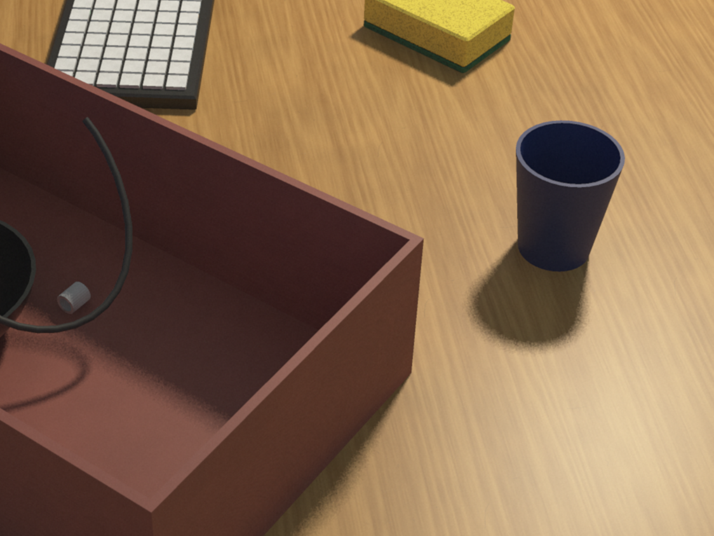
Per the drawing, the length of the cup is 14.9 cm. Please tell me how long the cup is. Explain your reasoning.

True span ≈ 14.9 cm (given)
There's nothing to calculate: the length is 14.9 cm.
